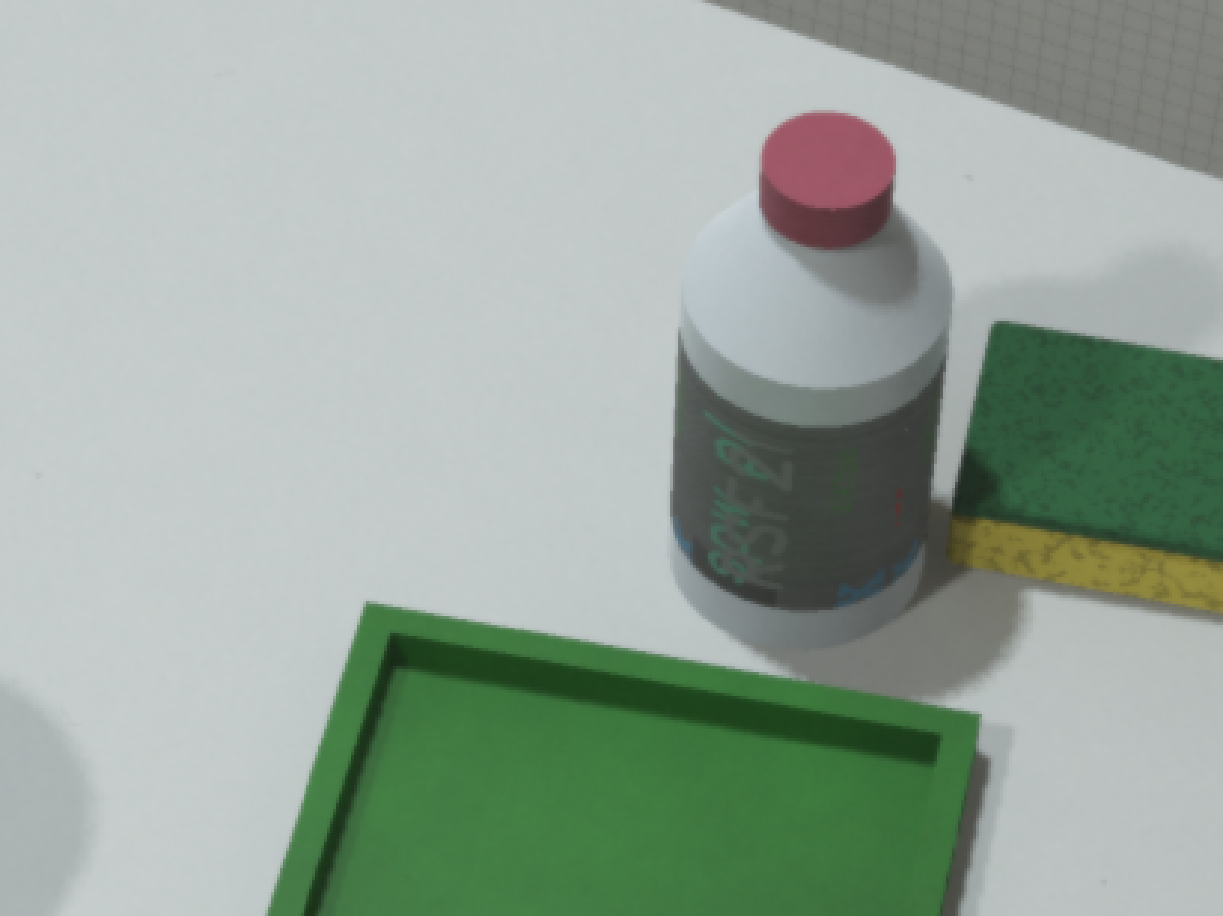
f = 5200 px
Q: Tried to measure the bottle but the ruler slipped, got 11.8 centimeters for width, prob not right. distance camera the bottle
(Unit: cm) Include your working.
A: True span ~ 6.0 cm
Edge pixels: (676, 371), (940, 389)
Span in pixels = sqrt((940 - 676)**2 + (389 - 371)**2) = 265 px
Distance from the camera = focal length * true span / span in pixels = 5200 * 6.0 / 265 = 117.7 cm
